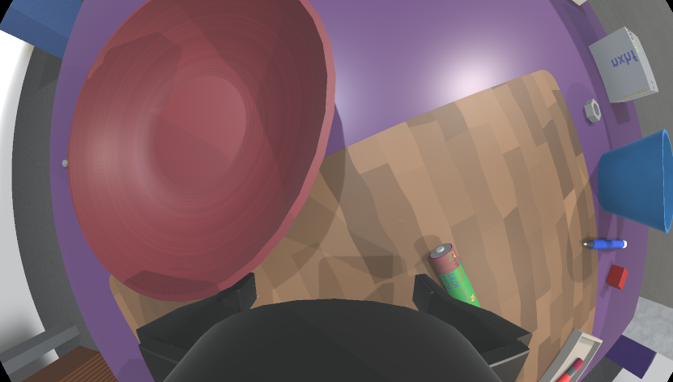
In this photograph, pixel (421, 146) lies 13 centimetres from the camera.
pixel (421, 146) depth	13 centimetres
